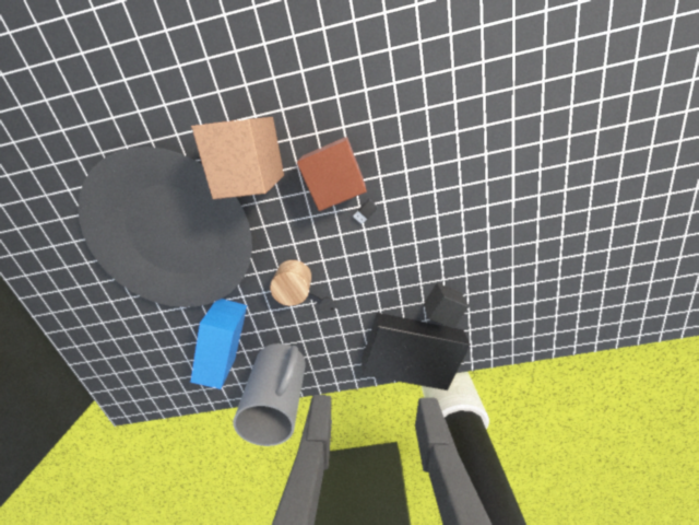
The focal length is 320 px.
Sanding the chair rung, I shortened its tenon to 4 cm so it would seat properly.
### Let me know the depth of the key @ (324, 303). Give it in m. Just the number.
0.44

